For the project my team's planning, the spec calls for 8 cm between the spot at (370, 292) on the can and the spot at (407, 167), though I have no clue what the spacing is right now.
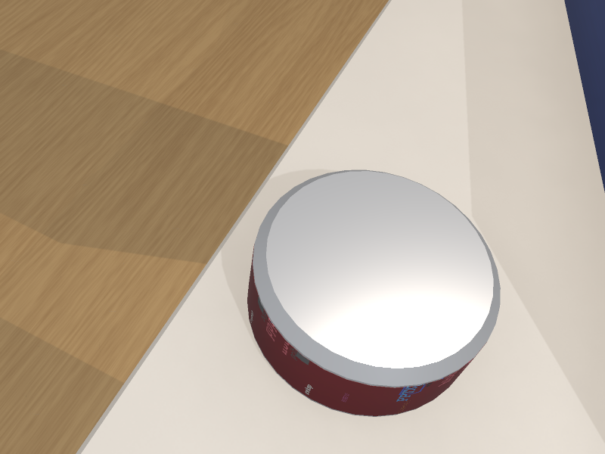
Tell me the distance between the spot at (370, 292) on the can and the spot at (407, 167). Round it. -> ~10 cm
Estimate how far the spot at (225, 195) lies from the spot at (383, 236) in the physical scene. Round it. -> ~110 cm
